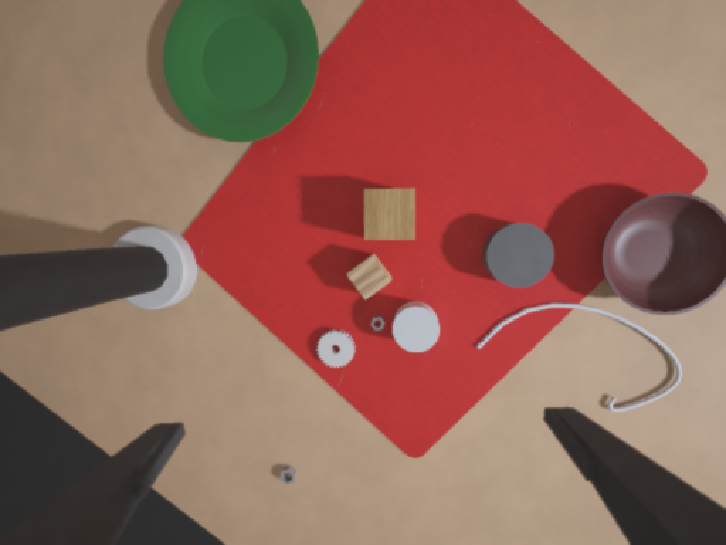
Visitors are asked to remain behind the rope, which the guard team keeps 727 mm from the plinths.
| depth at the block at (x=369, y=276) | 375 mm |
